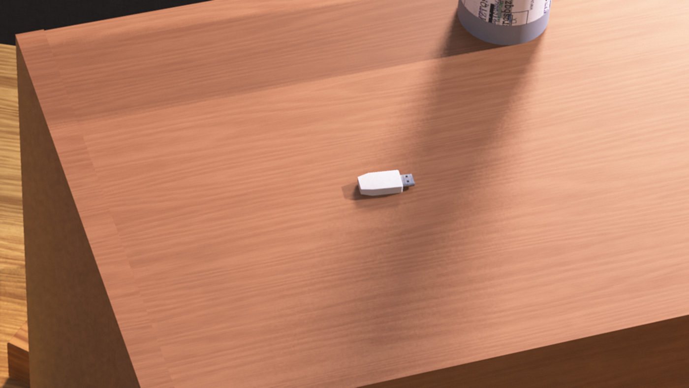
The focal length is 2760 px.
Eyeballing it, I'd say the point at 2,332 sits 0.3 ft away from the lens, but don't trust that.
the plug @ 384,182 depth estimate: 4.8 ft
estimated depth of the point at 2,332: 6.5 ft
